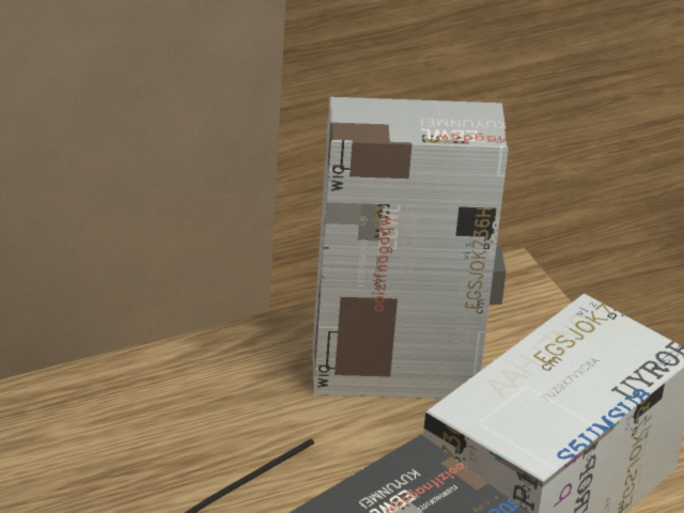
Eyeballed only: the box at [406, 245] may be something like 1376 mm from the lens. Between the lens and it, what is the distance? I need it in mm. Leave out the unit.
1208
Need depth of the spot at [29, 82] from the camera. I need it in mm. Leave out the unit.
1598
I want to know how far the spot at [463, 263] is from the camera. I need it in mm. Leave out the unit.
1216
